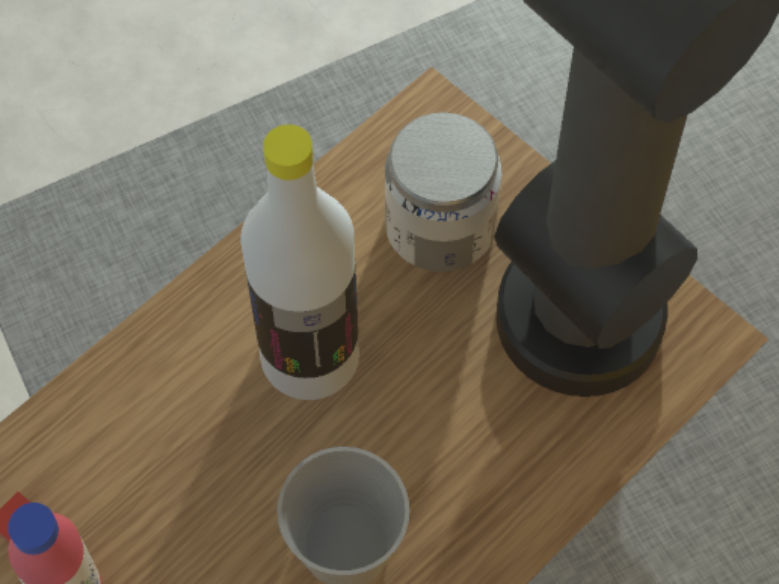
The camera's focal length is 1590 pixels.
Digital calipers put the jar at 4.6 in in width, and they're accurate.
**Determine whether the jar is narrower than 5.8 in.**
yes

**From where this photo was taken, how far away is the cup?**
62.4 in

